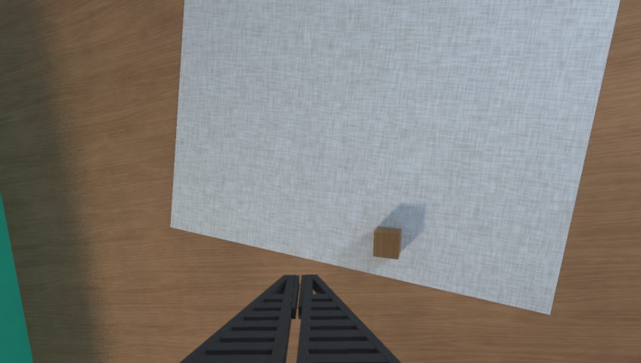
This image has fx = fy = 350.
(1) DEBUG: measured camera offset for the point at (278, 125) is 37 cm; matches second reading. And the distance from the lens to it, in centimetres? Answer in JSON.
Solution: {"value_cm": 37}
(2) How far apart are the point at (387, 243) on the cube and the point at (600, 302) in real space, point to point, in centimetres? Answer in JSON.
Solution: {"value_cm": 18.6}
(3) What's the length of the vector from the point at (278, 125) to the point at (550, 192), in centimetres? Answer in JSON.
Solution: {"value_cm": 26.3}
